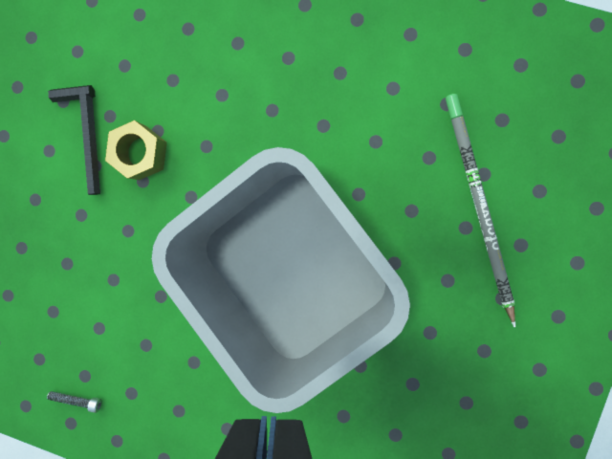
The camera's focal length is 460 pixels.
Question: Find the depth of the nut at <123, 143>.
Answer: The nut at <123, 143> sits about 30 cm away.

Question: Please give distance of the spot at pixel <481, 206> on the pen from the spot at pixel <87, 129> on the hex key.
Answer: About 26 cm, straight-line.

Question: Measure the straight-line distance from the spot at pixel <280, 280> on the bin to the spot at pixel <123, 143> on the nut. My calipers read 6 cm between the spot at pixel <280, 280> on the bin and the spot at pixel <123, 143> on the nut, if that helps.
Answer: I get 6 cm.

